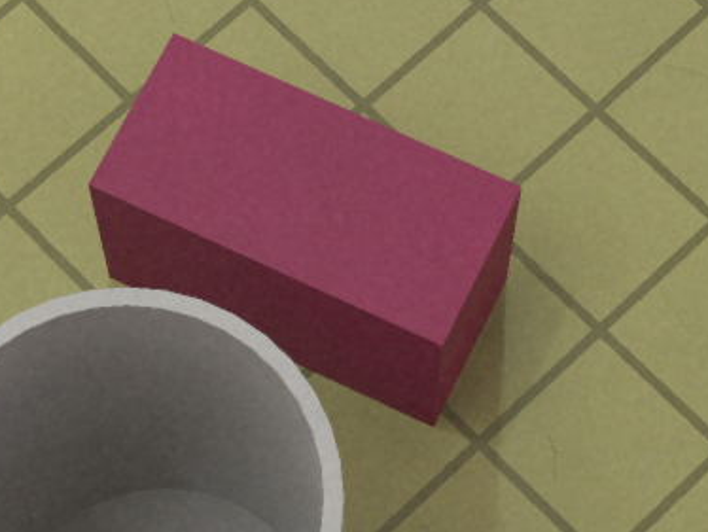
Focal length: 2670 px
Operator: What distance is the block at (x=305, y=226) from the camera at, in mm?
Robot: 489mm.
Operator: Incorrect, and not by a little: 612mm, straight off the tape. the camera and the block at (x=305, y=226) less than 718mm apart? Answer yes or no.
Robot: Yes.
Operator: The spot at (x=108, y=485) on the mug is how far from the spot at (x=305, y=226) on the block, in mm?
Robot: 82mm.
